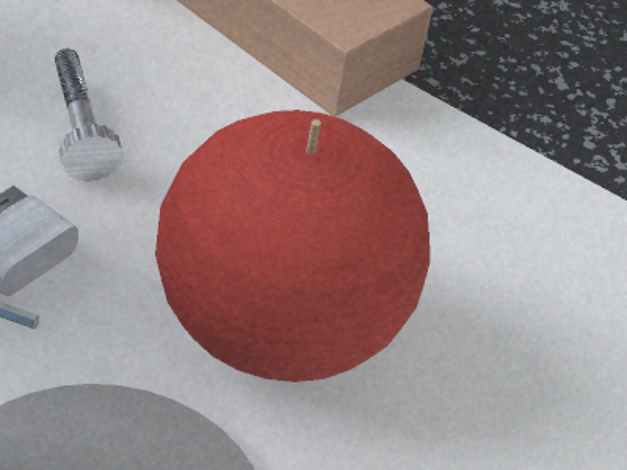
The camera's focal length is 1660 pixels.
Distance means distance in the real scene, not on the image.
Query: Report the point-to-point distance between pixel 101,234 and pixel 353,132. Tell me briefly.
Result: Looks like 9.6 centimeters.
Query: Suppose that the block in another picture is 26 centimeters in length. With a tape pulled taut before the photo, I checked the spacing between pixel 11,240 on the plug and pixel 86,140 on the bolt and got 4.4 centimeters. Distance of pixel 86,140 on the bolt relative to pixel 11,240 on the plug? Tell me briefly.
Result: I get 4.4 centimeters.
